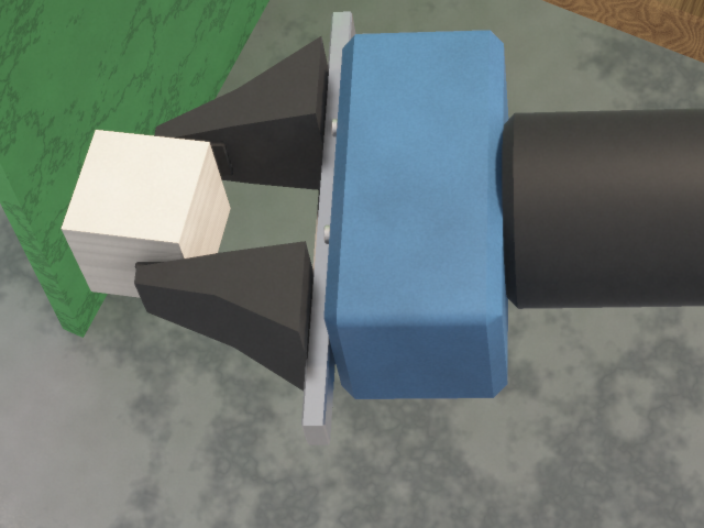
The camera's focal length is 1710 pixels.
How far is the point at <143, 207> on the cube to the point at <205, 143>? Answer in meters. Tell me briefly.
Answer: Looks like 0.025 metres.
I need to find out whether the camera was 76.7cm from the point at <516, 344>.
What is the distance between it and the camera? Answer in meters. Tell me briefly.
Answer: 1.489 metres, roughly.
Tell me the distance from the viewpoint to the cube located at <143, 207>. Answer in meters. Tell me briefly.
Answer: Around 0.456 metres.
